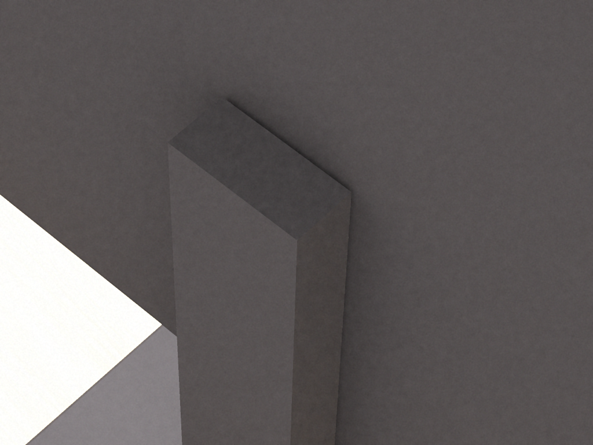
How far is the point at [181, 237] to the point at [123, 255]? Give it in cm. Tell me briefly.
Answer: Measured in 3D, the distance from the point at [181, 237] to the point at [123, 255] is 11.8 cm.
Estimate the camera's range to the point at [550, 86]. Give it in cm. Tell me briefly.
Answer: The point at [550, 86] has a depth from the camera of 56.6 cm.
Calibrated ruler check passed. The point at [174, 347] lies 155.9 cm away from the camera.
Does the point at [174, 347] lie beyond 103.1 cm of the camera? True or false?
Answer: true
